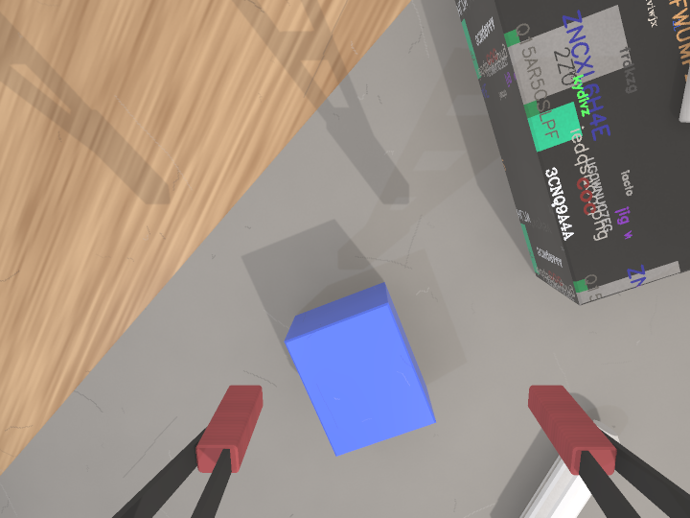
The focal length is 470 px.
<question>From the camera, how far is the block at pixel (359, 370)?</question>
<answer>approximately 18cm</answer>
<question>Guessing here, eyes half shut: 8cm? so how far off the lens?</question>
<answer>approximately 18cm</answer>
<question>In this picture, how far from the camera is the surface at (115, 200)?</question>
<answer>approximately 20cm</answer>
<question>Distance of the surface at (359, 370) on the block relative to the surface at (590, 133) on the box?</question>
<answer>approximately 11cm</answer>
